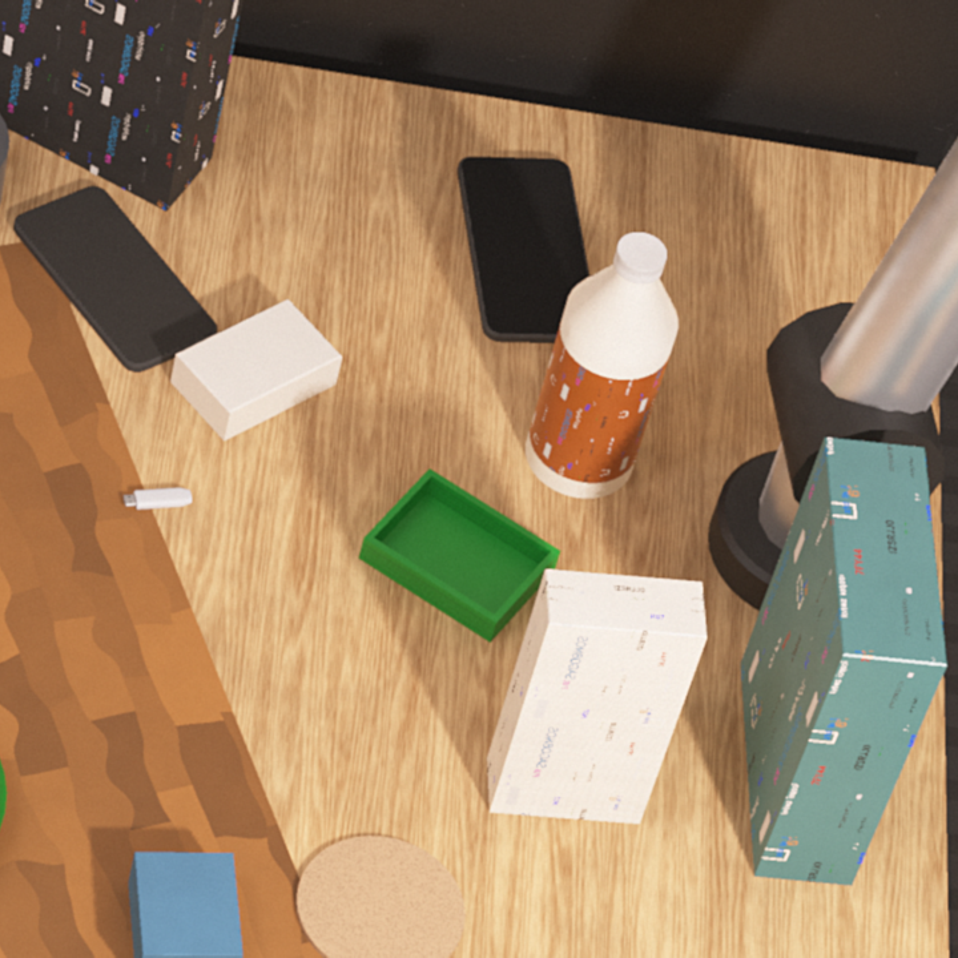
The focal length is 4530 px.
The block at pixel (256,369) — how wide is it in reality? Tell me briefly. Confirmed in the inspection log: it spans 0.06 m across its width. 0.06 m
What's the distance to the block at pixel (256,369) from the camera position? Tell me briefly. The depth is 2.69 m.
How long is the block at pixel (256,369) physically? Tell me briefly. It's 0.09 m long.
